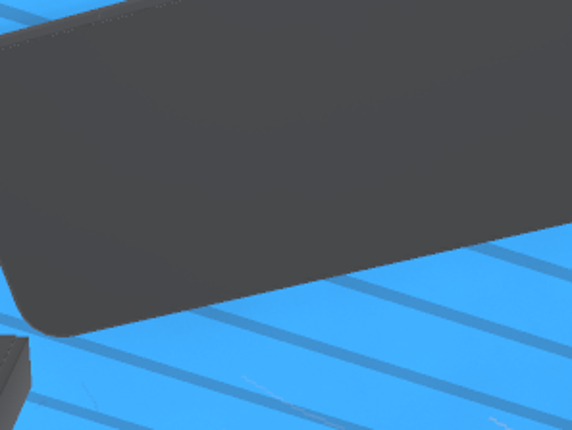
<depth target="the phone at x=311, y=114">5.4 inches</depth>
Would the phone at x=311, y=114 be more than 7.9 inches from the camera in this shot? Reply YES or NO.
NO
